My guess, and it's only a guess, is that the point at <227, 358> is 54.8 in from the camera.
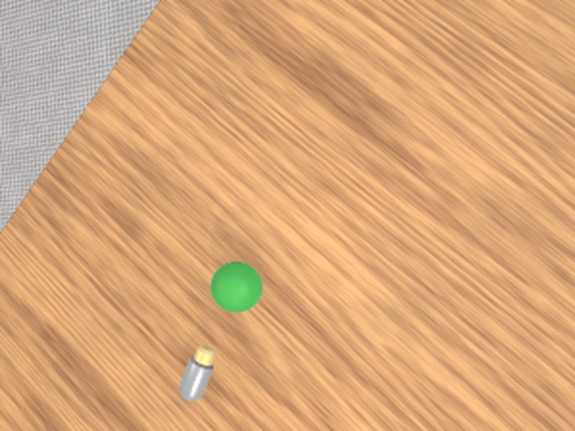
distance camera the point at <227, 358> ~15 in
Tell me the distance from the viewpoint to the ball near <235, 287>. ~13.5 in
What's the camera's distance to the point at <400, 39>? ~14.9 in
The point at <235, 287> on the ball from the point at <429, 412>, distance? ~6.6 in
